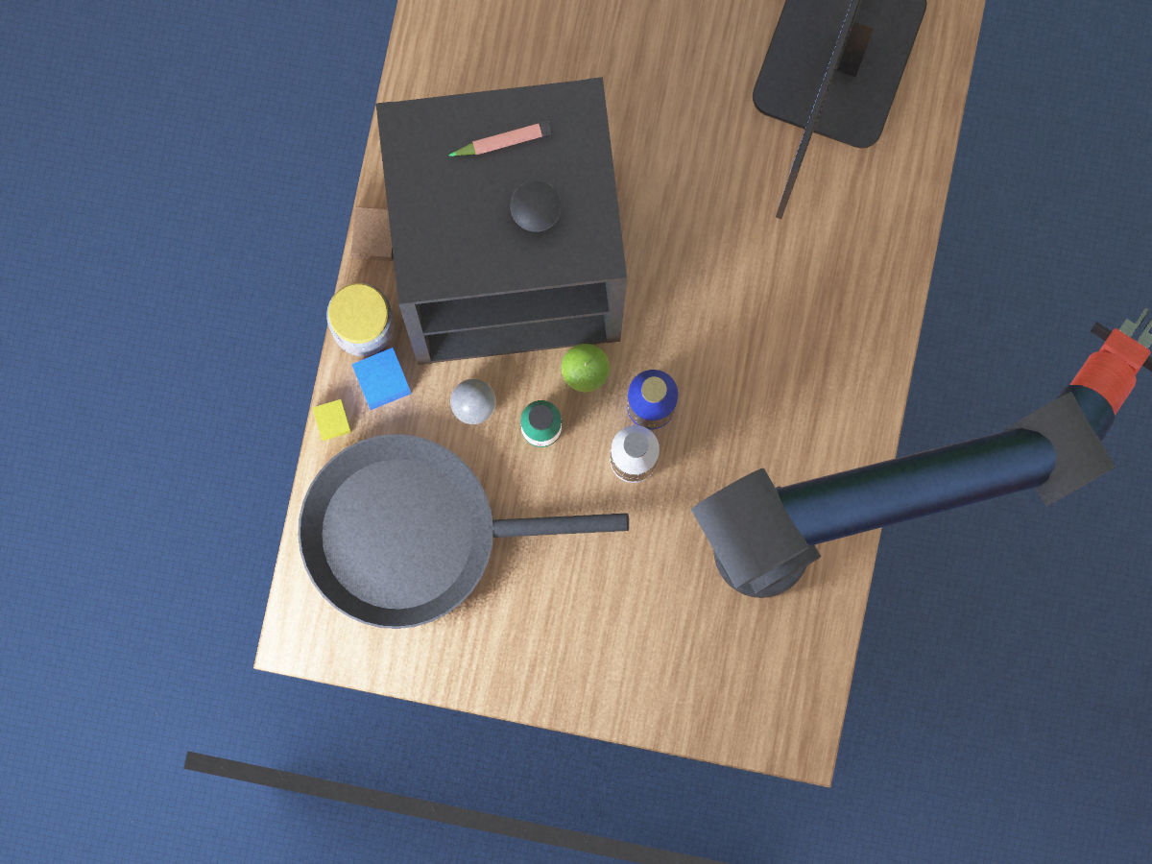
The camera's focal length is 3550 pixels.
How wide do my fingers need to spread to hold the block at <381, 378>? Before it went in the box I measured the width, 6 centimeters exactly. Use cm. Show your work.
Actual size ~ 6.0 cm (from the question)
Answer: 6.0 cm
